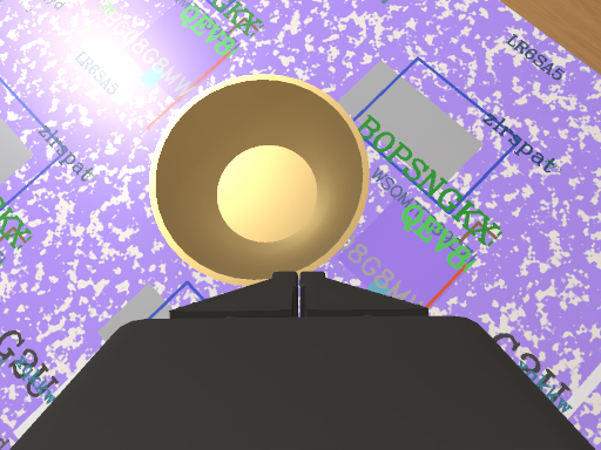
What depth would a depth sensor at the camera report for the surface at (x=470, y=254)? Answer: Approx. 21.8 cm.
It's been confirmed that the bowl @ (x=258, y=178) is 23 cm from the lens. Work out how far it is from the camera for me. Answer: 23 cm.
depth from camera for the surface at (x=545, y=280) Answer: Approx. 21.3 cm.
